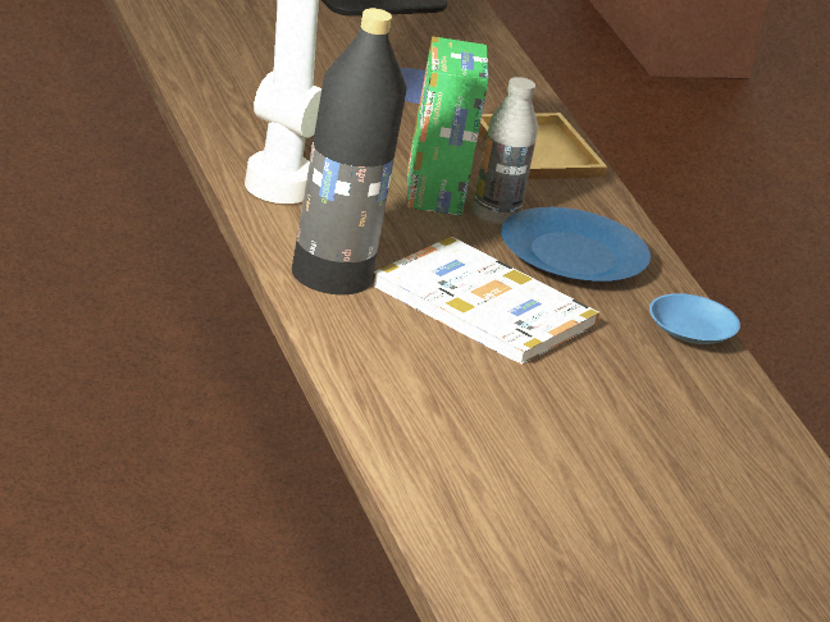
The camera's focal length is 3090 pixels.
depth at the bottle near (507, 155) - 349 cm
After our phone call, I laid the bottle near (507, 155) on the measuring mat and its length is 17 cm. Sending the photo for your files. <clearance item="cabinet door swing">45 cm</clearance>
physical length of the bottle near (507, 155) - 17 cm
